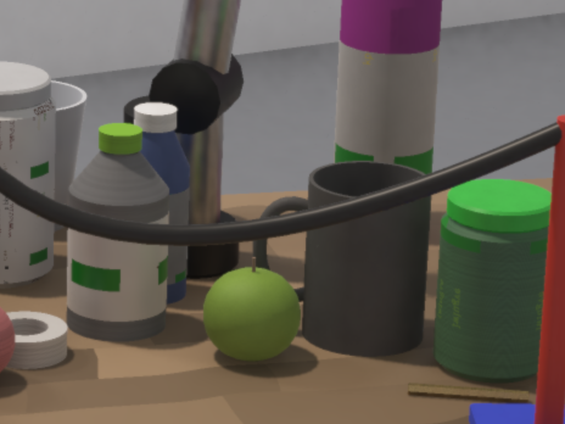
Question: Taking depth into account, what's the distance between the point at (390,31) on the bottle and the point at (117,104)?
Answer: about 2.94 m

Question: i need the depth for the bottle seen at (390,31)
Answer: about 2.08 m

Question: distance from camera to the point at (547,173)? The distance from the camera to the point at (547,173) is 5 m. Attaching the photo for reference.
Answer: 5 m

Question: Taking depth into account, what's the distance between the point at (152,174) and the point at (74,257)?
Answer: about 0.08 m

